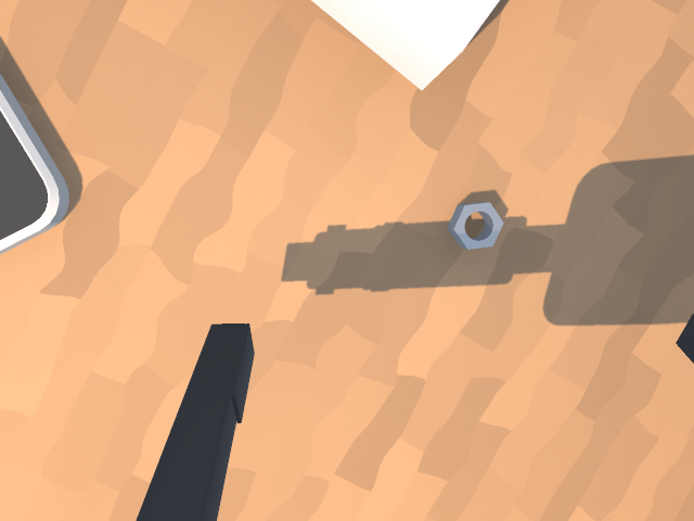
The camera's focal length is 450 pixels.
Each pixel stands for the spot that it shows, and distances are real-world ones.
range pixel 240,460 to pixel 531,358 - 9.8 centimetres
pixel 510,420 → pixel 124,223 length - 13.4 centimetres
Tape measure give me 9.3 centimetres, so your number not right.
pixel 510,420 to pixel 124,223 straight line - 9.3 centimetres
